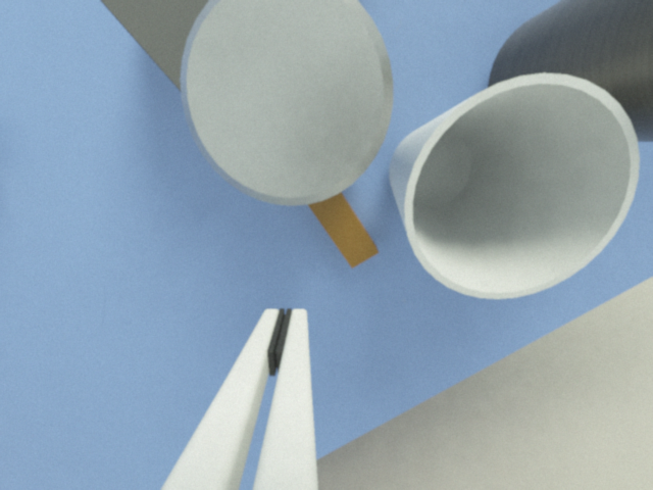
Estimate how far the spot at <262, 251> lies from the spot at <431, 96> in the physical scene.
about 165 mm
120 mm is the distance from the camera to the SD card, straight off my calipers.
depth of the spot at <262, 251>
about 237 mm
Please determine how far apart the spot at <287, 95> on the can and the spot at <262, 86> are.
about 8 mm
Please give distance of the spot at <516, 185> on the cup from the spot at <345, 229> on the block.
about 107 mm
